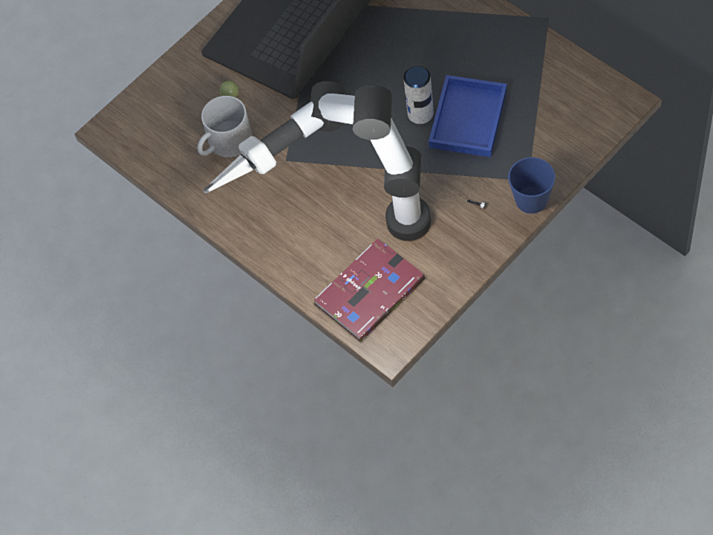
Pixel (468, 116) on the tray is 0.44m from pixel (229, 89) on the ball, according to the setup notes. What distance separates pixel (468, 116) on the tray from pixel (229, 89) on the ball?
0.44m
